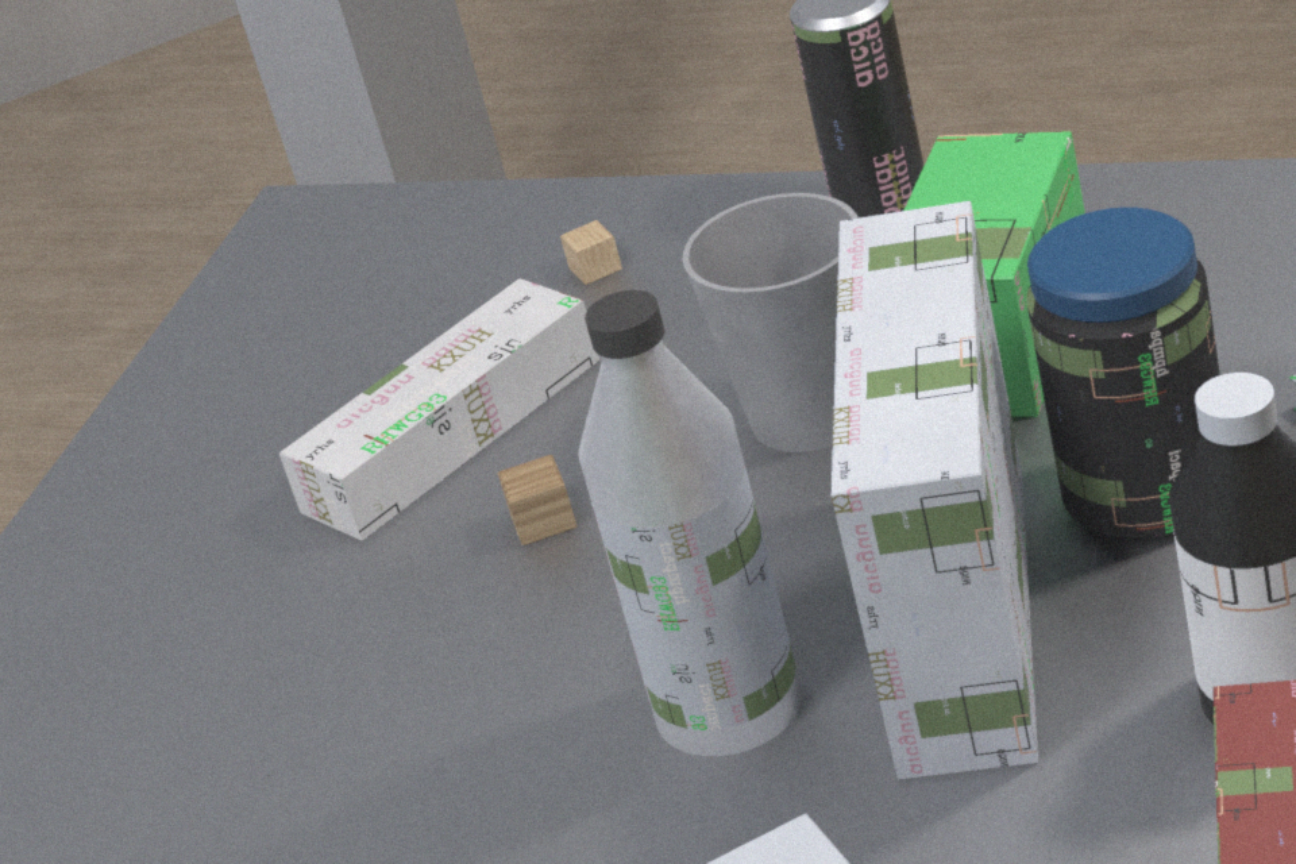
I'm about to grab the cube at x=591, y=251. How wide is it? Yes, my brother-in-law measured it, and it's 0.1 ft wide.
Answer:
The stated value is 0.1 ft.
